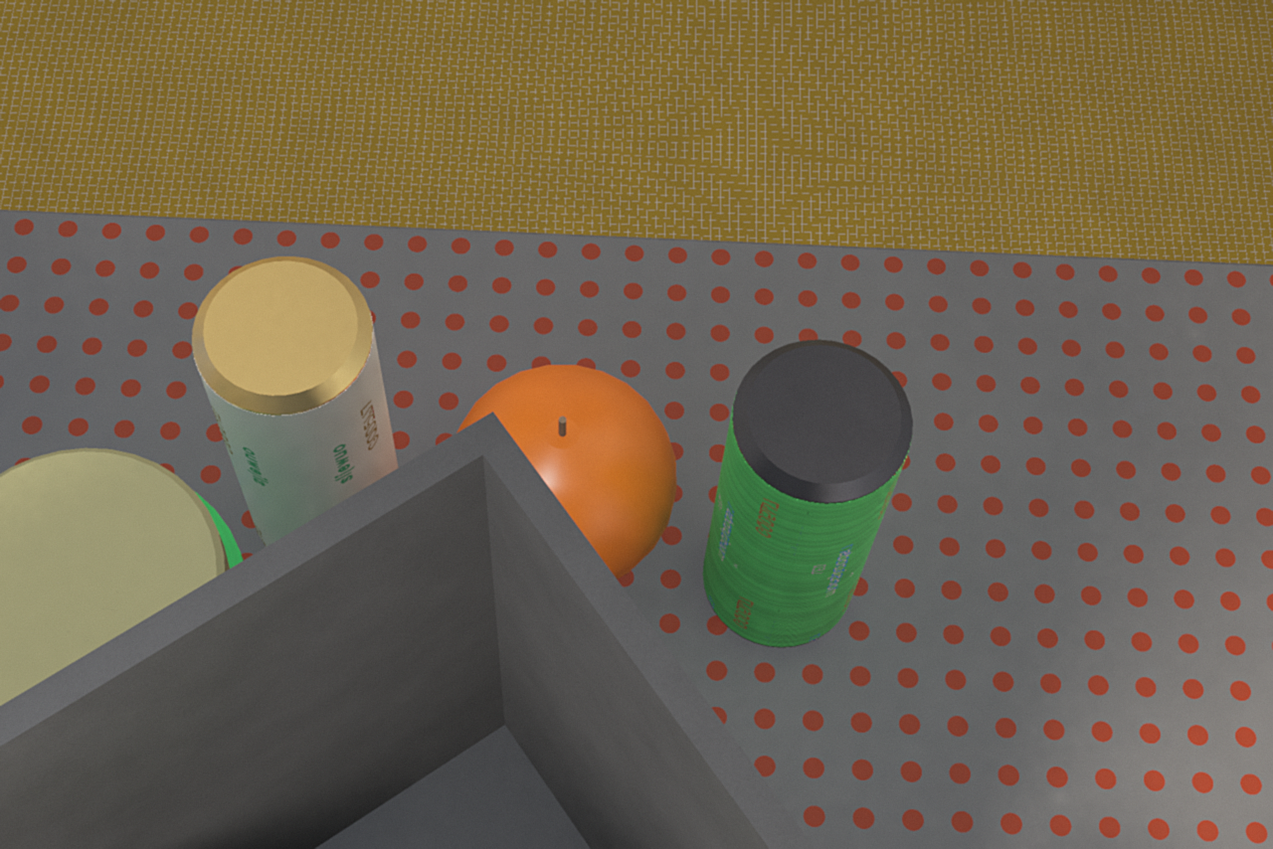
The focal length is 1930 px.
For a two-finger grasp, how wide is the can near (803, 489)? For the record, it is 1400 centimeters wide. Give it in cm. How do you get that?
1400 centimeters can't be right, so I'll go by the picture.
Distance from the camera ≈ 58.1 cm
Endpoints: (720, 473), (883, 514)
Span in pixels = √((883 − 720)² + (514 − 473)²) = 168 px
Actual span = distance from the camera × span in pixels ÷ focal length = 58.1 × 168 ÷ 1930 = 5.1 cm
